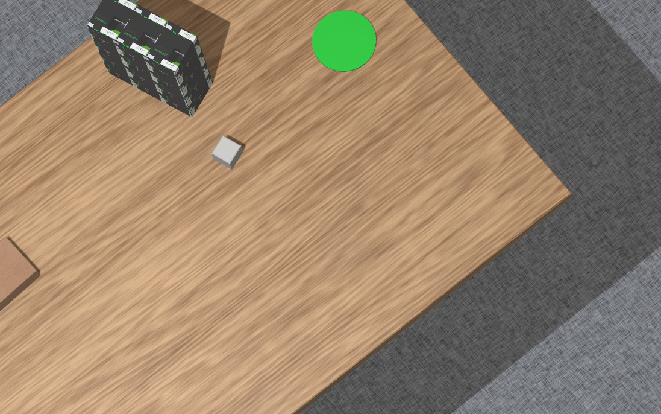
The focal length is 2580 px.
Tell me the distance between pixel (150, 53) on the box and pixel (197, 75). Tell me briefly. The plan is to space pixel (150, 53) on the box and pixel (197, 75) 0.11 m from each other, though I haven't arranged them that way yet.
Measured point to point, pixel (150, 53) on the box and pixel (197, 75) are 0.13 m apart.

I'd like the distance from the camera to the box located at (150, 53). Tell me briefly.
Measured from the camera, the box located at (150, 53) is 3.68 m away.

